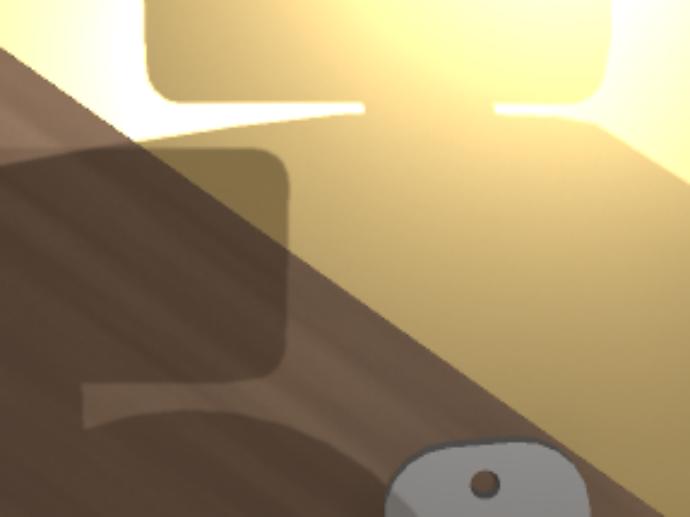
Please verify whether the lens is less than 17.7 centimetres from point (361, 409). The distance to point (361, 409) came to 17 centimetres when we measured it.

yes

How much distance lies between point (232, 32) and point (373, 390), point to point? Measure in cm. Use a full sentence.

The direct distance between point (232, 32) and point (373, 390) works out to 4.6 centimetres.

